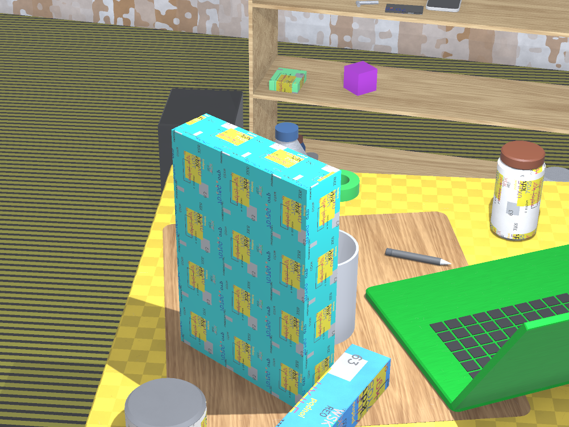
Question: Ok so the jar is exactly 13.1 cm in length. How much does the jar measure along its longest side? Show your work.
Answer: Actual size ≈ 13.1 cm (as stated)
No estimate is needed, so the answer is 13.1 cm.
